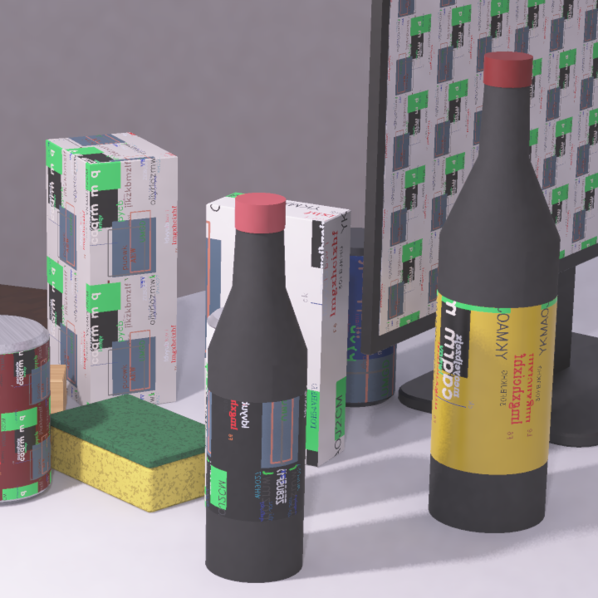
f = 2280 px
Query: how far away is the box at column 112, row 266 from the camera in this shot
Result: 1.64 m.
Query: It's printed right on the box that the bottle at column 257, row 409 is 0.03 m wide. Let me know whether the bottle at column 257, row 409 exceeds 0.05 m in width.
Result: No.
